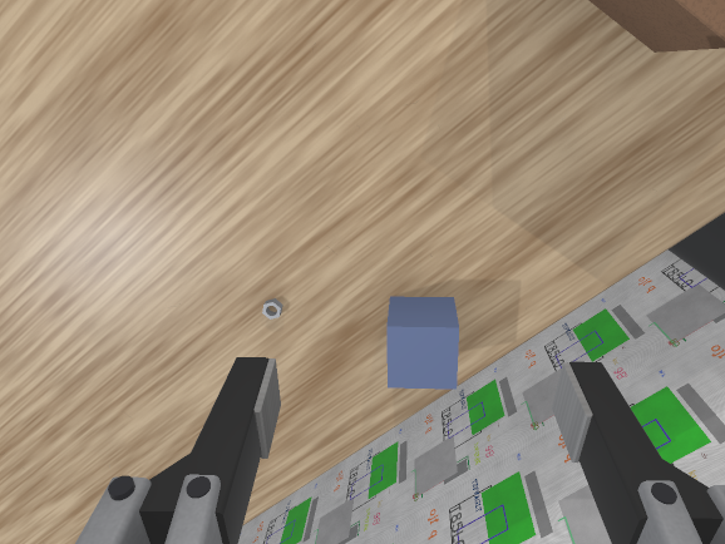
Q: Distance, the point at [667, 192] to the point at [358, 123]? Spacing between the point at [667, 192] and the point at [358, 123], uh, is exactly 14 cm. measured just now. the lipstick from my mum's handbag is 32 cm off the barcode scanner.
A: 14 cm
